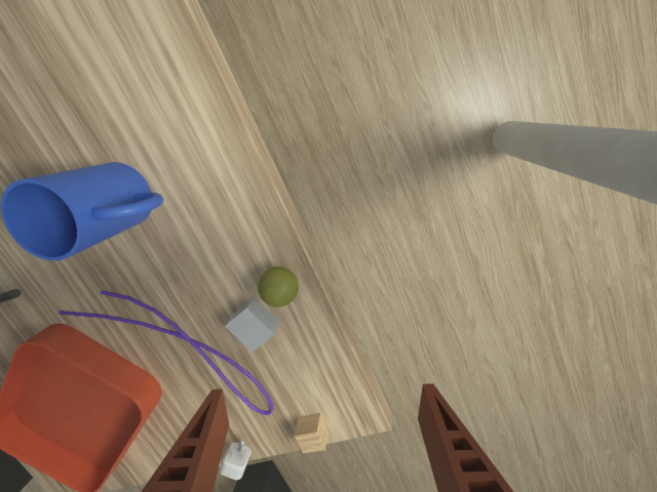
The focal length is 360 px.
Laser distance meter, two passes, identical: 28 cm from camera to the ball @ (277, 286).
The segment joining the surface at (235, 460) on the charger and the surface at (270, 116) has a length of 78.4 cm.
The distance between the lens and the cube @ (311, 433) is 34 cm.
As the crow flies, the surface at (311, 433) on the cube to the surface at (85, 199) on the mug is 27.4 cm.
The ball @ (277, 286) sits 28 cm from the camera.
